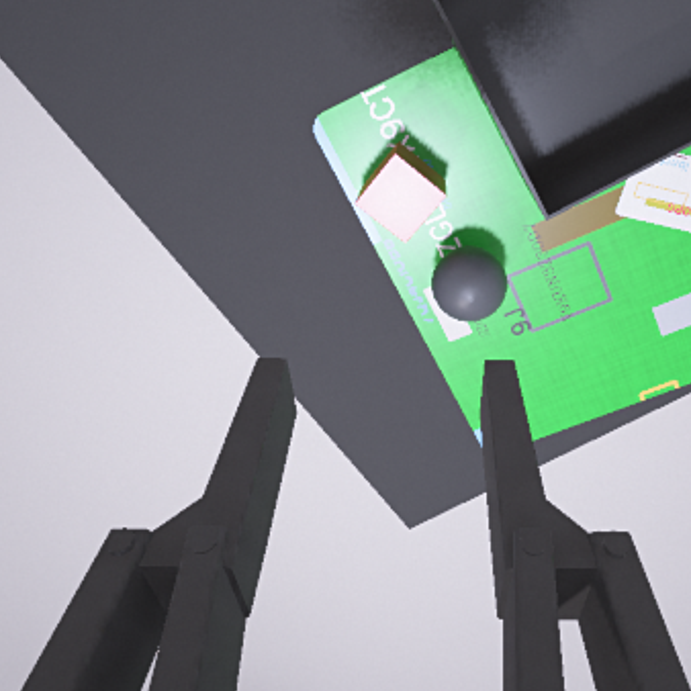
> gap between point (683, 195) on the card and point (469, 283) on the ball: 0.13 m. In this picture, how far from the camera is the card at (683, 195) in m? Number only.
0.291
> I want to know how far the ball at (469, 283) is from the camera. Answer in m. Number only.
0.292
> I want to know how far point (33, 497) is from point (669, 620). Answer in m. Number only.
1.299
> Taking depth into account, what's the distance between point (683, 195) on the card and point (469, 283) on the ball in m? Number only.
0.13
